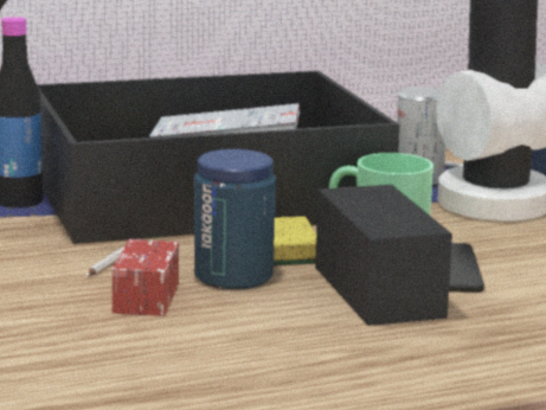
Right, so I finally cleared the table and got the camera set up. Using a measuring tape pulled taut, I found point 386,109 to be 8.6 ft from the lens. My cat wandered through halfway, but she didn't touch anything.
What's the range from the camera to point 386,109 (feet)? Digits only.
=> 8.6
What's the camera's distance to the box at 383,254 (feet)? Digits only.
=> 5
